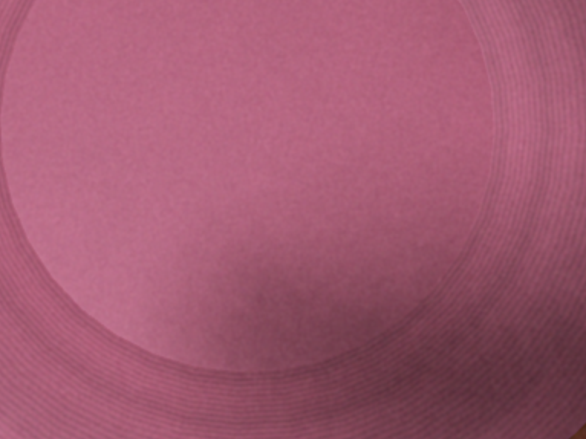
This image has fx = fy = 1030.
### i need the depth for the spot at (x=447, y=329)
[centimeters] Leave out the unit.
29.8

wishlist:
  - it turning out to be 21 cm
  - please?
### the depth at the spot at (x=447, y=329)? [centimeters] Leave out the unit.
29.8

